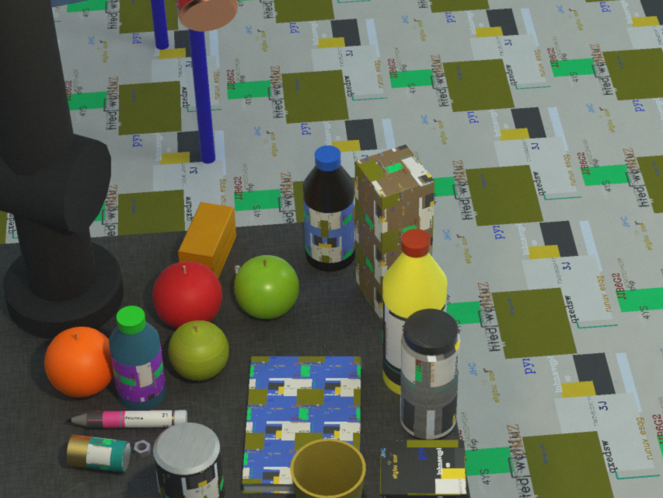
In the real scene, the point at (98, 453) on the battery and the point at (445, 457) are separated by 0.37 m, point to point.
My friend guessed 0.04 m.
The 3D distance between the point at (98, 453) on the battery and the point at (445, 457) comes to 0.37 m.
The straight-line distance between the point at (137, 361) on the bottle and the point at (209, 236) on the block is 0.23 m.
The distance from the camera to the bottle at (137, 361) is 1.83 m.
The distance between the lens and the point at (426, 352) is 1.75 m.
